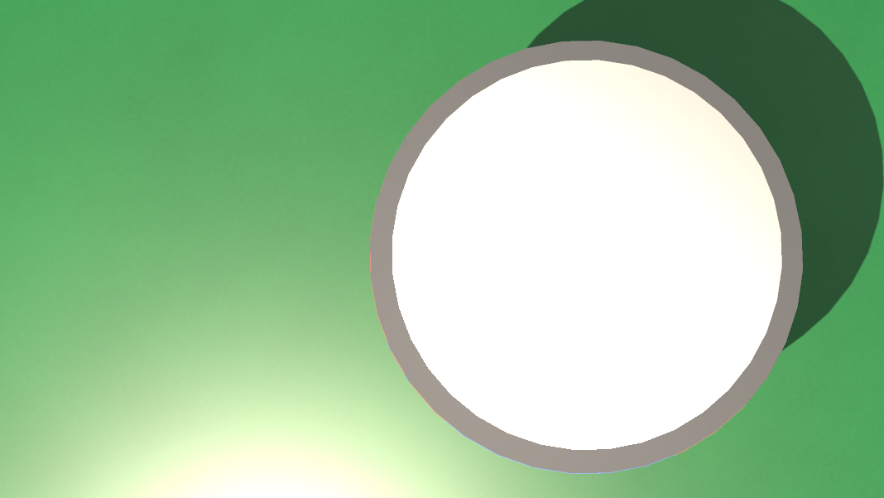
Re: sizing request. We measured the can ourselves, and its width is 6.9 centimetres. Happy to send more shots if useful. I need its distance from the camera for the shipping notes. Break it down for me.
Real span = 6.9 cm (as stated)
Opposite edges: (370, 257), (802, 257)
Span in the image = 802 - 370 = 432 px
Focal length ~ 2360 px
Distance = focal length * real span / span in the image = 2360 * 6.9 / 432 = 37.7 cm
